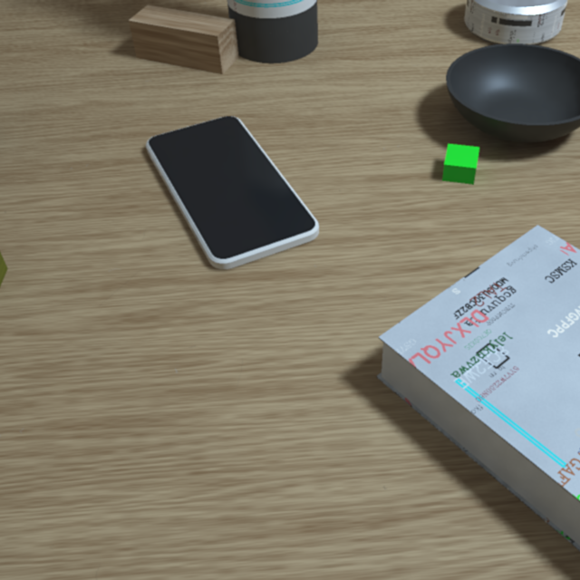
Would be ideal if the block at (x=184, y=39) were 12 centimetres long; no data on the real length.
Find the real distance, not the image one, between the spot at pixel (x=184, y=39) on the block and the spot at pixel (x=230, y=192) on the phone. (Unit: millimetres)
It's about 188mm.
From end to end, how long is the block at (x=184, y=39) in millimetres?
Estimated 89mm.
